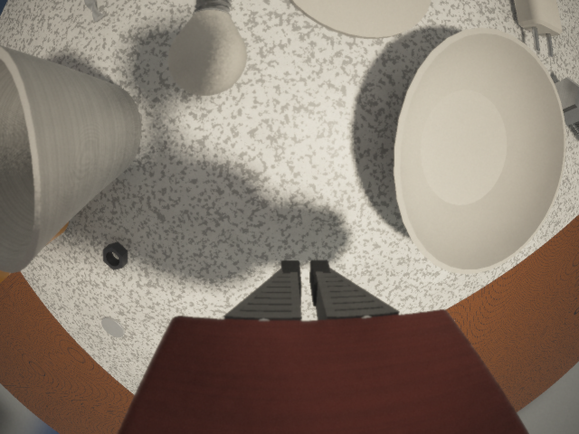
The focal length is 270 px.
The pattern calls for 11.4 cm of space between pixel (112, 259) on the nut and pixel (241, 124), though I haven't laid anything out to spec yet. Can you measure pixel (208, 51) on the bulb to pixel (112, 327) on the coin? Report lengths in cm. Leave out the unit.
21.9
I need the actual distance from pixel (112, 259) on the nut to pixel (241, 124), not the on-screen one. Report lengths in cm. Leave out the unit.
12.5
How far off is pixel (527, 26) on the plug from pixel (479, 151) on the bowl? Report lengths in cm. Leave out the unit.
10.8
